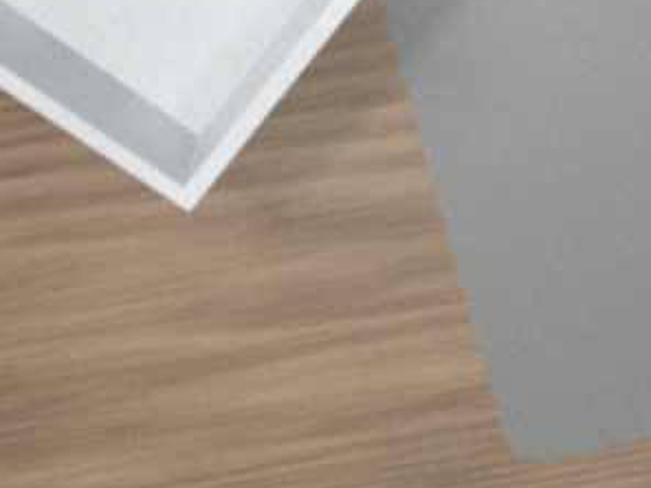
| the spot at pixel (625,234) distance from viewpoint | 24.3 cm |
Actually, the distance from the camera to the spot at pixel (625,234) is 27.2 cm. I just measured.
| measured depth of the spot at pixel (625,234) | 27.2 cm |
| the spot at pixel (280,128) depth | 25.8 cm |
